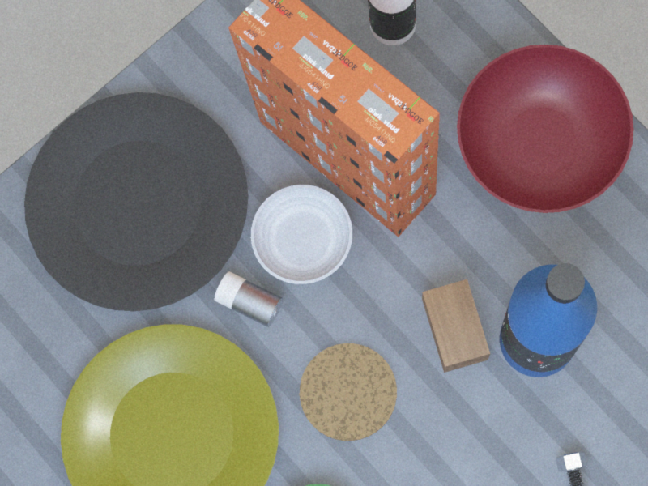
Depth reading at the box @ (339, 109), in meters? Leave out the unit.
1.3
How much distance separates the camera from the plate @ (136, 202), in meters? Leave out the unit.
1.58
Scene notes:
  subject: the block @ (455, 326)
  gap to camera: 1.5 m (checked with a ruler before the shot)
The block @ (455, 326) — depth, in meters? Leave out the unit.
1.5
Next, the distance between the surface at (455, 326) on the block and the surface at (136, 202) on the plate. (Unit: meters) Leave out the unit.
0.36
